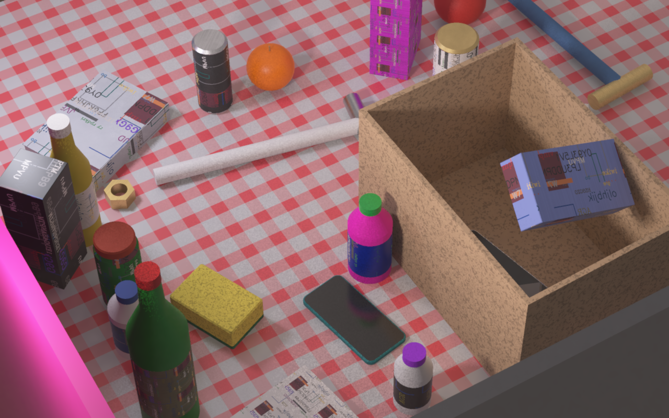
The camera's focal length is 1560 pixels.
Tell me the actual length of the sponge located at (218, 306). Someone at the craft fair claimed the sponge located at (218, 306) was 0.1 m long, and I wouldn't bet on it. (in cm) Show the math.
Depth ~ 211.5 cm
Edge pixels: (180, 283), (253, 328)
Size in pixels = sqrt((253 - 180)**2 + (328 - 283)**2) = 86 px
Physical size = depth * size in pixels / focal length = 211.5 * 86 / 1560 = 11.7 cm
